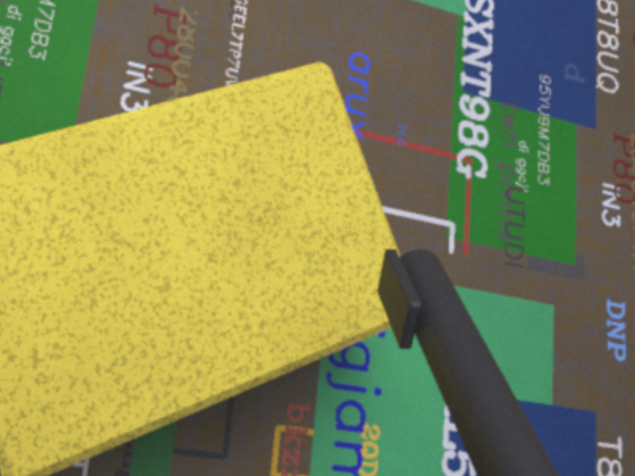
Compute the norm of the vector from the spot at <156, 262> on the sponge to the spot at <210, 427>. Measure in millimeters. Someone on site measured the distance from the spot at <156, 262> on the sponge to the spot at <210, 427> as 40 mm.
40 mm
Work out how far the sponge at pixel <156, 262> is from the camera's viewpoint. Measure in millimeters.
About 104 mm
